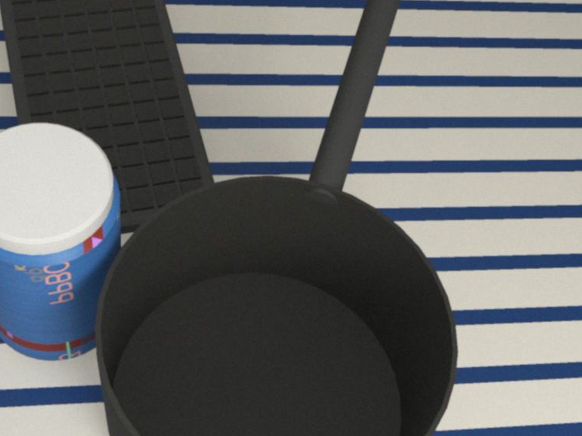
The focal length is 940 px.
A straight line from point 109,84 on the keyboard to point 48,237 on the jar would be 253 mm long.
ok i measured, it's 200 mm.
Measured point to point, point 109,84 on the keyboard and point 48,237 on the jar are 200 mm apart.
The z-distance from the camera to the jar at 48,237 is 386 mm.
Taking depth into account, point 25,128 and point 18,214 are 45 mm apart.
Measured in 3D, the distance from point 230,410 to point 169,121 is 179 mm.
